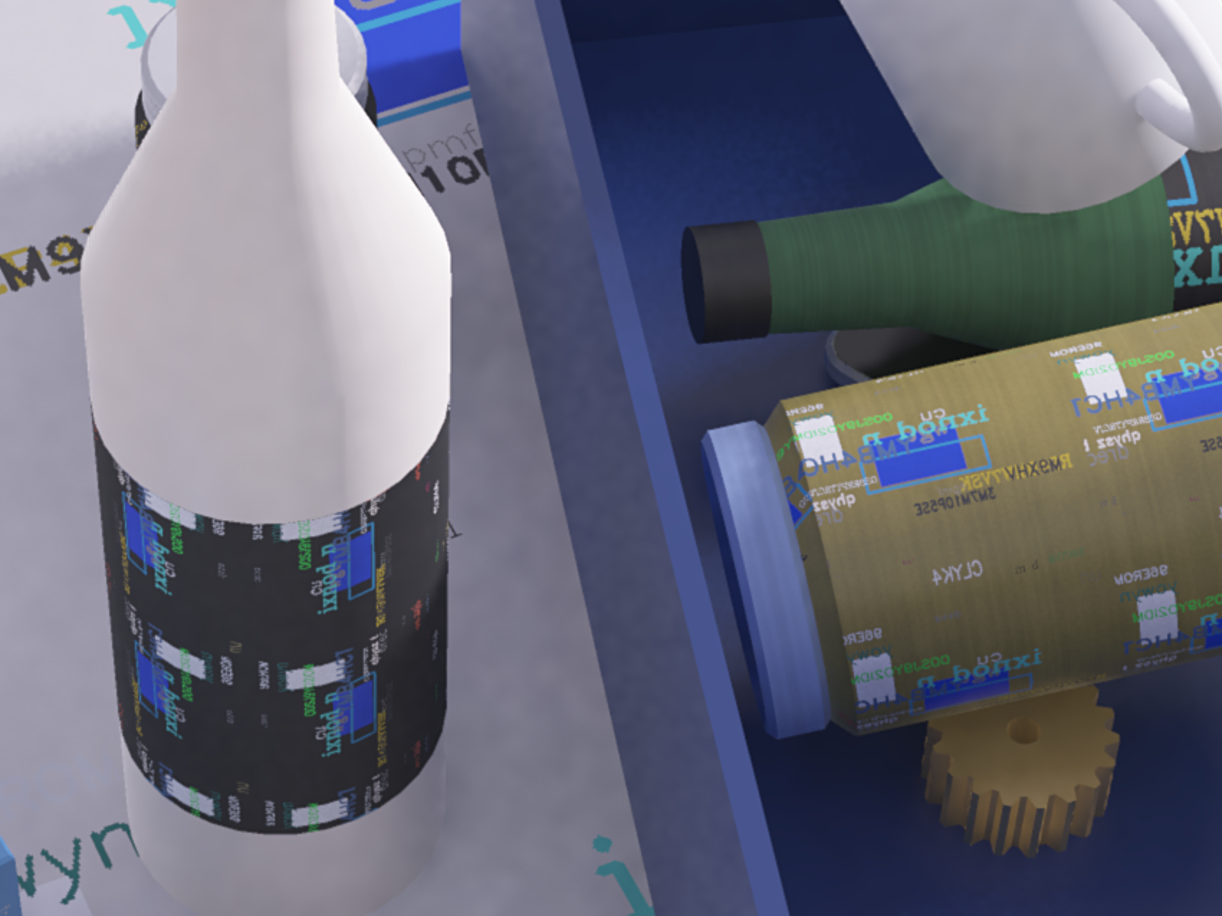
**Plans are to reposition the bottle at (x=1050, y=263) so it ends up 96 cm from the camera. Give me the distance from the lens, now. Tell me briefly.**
Roughly 100.6 cm.

